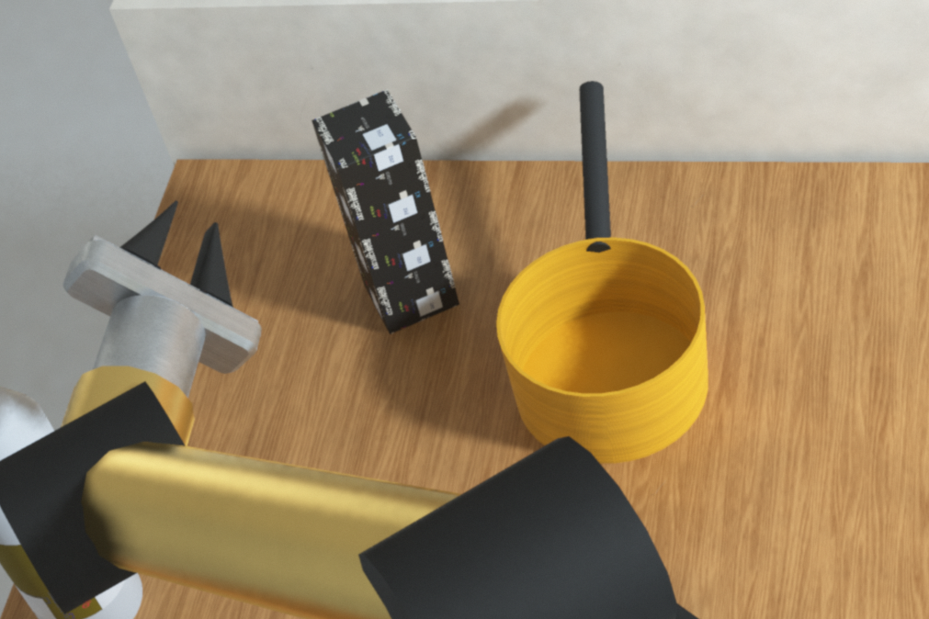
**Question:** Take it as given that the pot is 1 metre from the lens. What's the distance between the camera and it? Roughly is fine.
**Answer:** 1 metre.

